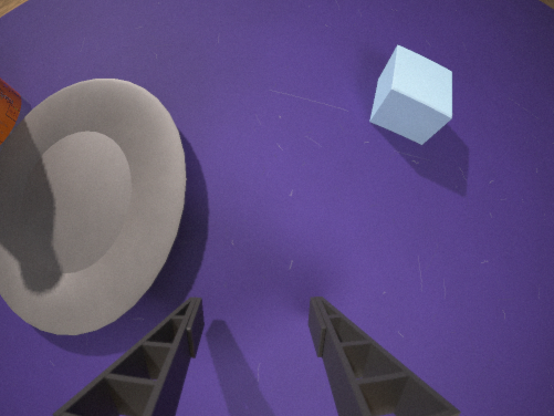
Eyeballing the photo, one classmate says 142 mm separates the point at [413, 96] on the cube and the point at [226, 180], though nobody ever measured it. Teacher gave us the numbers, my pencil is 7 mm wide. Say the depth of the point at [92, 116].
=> 165 mm
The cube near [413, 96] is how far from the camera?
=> 142 mm
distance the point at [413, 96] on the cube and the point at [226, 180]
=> 119 mm
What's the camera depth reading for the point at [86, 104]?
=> 164 mm
